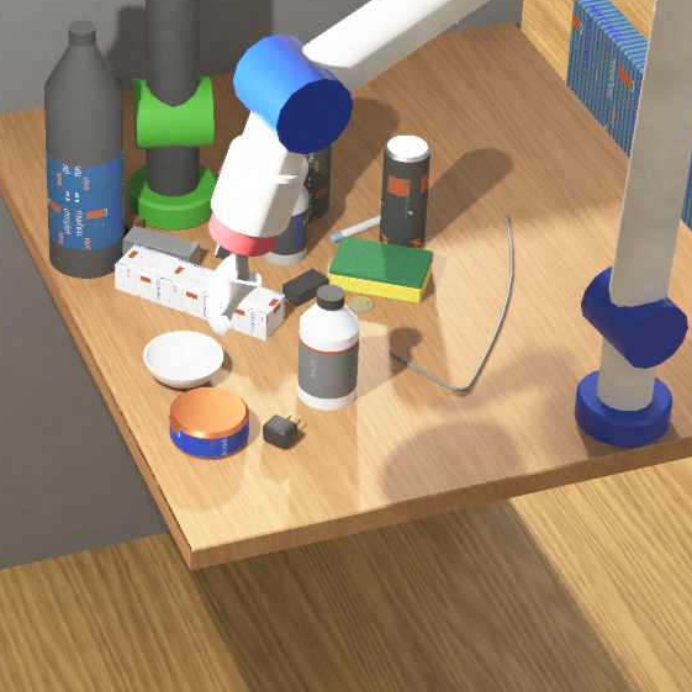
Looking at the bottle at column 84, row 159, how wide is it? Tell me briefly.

0.3 ft, roughly.

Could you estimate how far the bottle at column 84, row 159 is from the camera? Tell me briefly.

Around 10.1 ft.

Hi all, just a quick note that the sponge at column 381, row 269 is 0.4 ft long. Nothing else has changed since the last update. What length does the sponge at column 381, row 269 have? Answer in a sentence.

It's 0.4 ft long.

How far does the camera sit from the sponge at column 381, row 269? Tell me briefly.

11.3 ft from the camera.

